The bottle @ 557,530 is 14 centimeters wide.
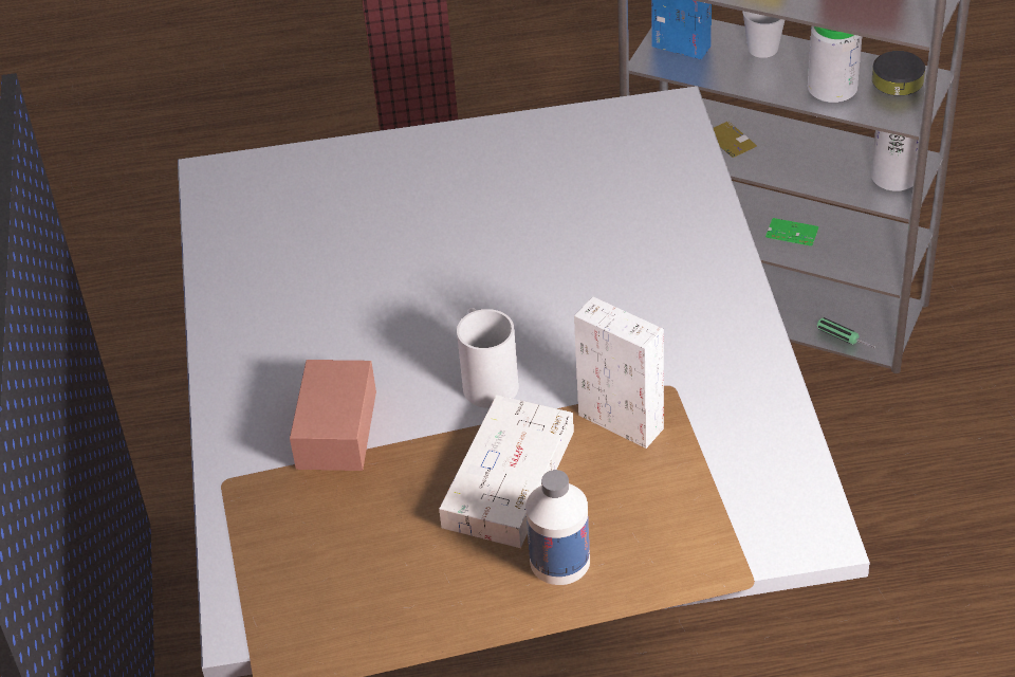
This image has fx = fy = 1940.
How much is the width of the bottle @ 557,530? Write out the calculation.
Physical size: about 14.0 cm (your figure)
Answer: 14.0 cm
